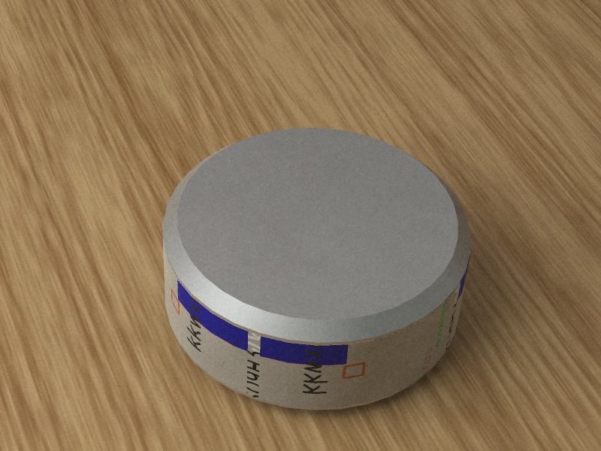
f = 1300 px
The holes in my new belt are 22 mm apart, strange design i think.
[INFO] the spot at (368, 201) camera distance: 361 mm
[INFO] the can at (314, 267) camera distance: 341 mm
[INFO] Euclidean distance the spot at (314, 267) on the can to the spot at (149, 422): 60 mm
